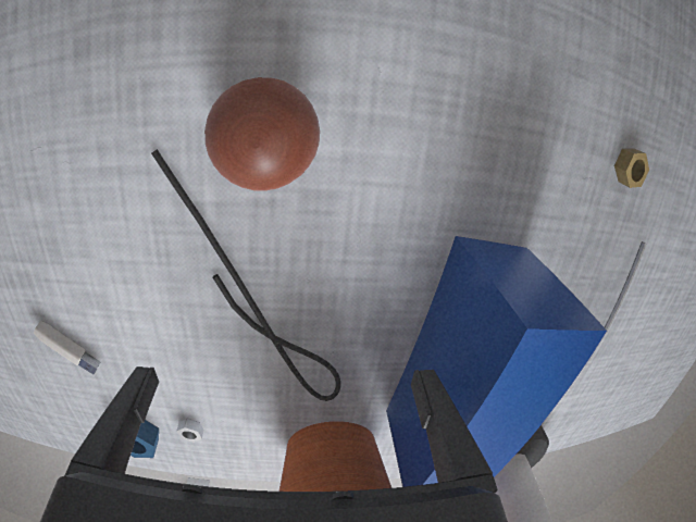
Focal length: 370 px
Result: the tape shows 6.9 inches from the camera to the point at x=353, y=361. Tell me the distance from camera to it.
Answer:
6.9 inches.
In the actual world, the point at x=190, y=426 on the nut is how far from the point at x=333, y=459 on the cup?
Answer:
3.3 inches.
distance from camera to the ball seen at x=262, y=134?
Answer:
3.4 inches.
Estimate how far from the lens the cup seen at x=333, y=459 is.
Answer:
6.8 inches.
